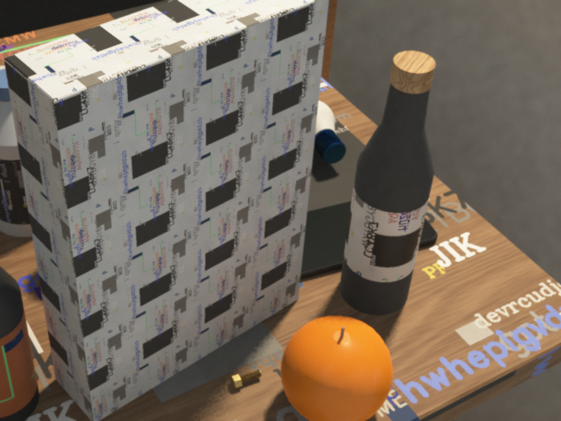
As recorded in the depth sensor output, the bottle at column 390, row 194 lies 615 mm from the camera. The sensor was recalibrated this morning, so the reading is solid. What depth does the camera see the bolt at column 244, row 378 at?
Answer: around 631 mm
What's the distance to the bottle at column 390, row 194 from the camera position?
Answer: 615 mm
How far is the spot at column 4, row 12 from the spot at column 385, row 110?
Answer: around 589 mm
